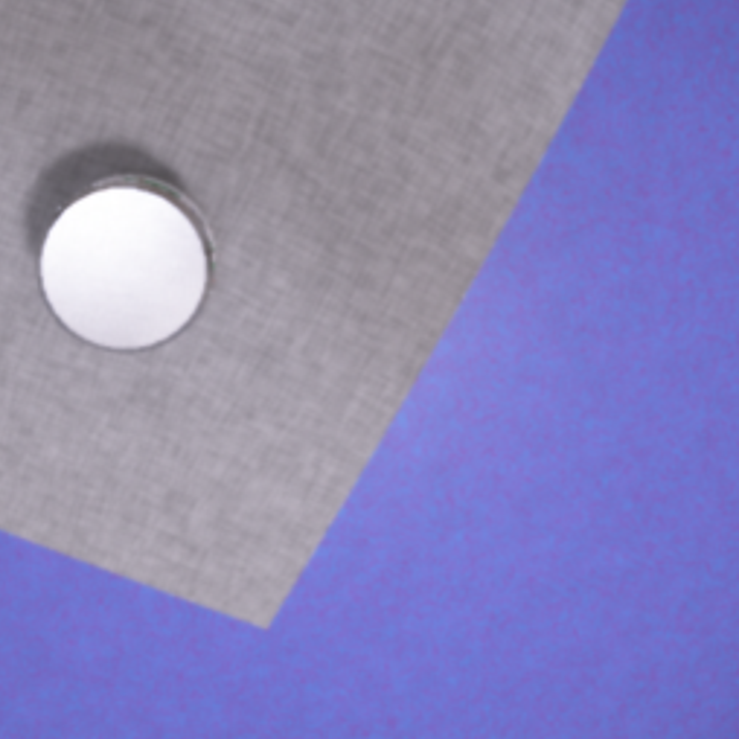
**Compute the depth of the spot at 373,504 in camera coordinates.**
139 cm.

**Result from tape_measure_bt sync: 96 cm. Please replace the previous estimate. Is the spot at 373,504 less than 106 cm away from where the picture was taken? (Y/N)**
Y

